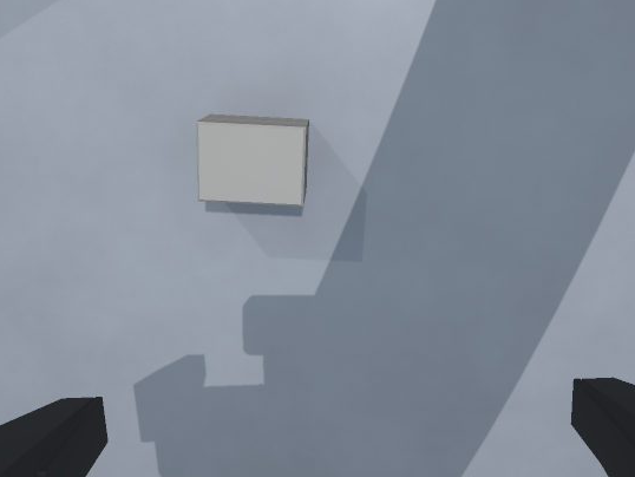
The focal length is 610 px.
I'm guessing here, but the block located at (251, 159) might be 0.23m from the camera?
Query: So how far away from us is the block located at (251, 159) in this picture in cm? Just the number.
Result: 26.8
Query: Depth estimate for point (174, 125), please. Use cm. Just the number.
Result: 29.7
